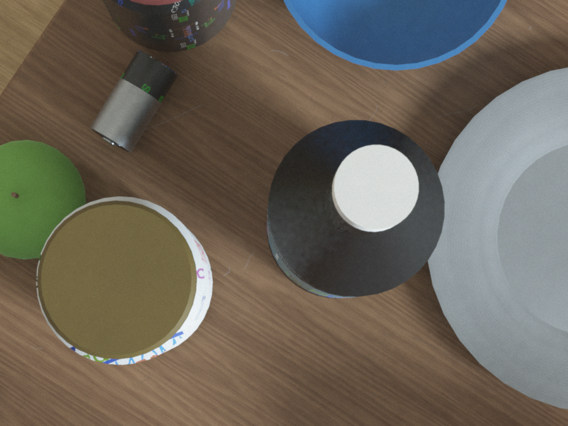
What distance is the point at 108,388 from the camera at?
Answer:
0.83 m.
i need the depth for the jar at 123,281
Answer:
0.693 m.
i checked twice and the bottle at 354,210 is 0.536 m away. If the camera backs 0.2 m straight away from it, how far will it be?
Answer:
0.736 m.
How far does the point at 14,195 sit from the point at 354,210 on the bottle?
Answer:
0.282 m.
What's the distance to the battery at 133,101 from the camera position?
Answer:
0.814 m.
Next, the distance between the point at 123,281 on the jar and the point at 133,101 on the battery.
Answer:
0.151 m.
